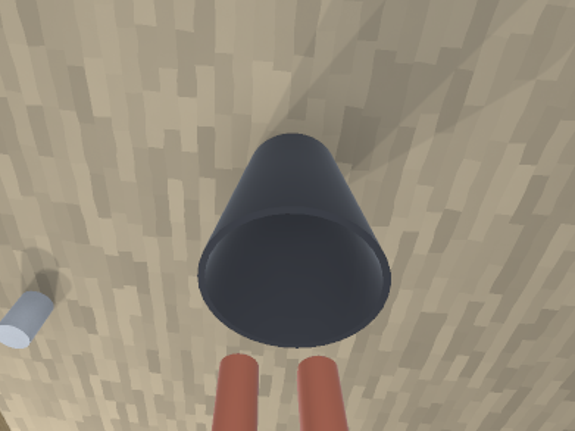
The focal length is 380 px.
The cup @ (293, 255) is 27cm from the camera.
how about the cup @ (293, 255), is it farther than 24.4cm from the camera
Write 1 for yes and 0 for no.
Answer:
1
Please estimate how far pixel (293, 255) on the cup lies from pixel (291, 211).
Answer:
about 10.6cm
